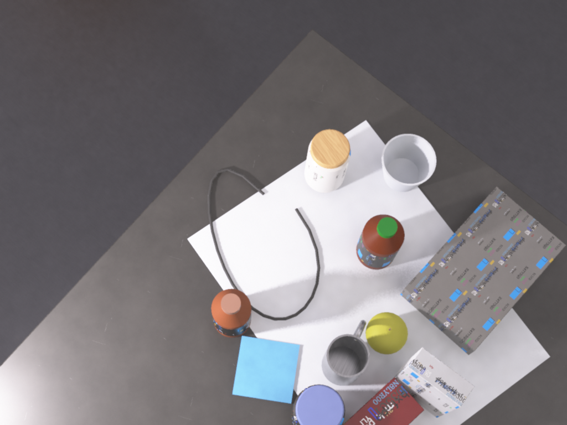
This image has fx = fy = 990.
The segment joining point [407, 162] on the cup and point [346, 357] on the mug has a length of 0.35 m.
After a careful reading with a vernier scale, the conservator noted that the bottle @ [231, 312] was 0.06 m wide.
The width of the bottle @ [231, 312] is 0.06 m.
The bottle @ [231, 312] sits 1.5 m from the camera.
